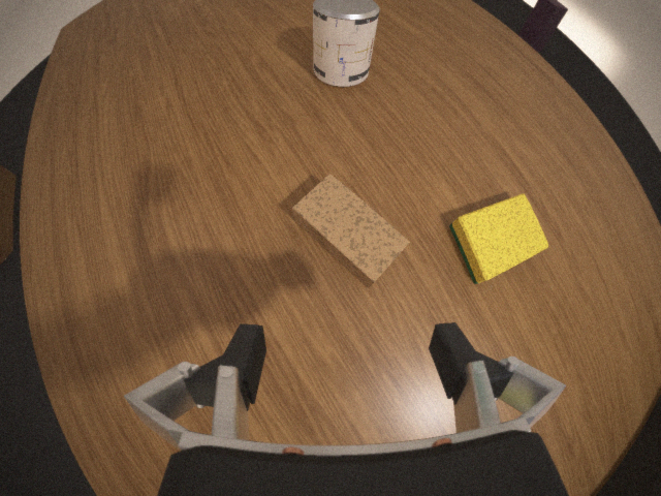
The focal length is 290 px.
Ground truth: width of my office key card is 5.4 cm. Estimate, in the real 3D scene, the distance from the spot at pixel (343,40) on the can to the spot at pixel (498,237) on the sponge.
26.3 cm
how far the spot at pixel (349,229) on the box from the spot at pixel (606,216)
42.1 cm
